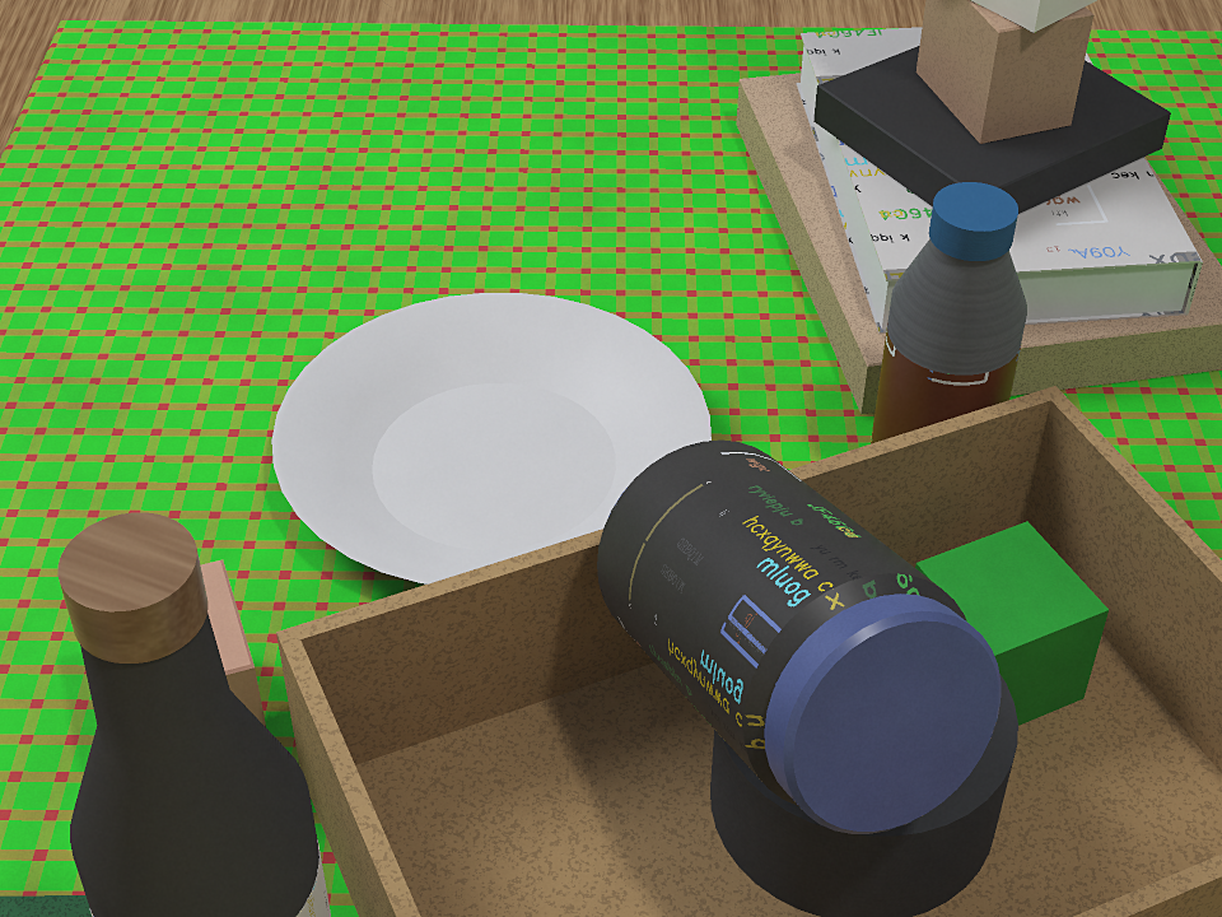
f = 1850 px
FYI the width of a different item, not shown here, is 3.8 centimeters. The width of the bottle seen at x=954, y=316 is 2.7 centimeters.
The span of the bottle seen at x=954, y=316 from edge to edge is 2.7 centimeters.
